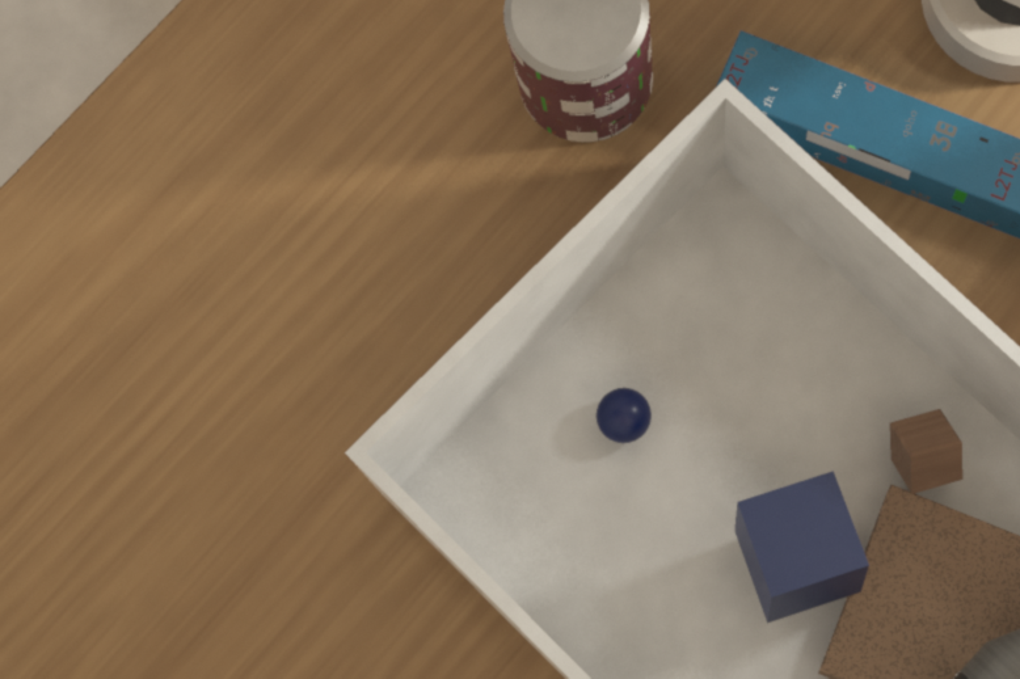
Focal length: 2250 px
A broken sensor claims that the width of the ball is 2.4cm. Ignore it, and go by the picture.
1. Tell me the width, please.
About 2.8cm across.
